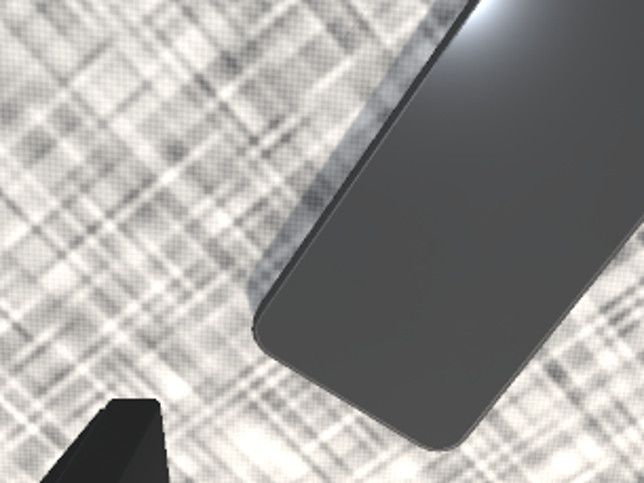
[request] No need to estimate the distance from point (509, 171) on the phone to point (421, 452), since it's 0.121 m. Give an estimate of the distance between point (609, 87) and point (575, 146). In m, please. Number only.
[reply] 0.022
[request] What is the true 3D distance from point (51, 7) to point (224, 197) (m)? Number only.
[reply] 0.083
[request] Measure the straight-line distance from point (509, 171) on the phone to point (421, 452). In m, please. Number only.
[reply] 0.121
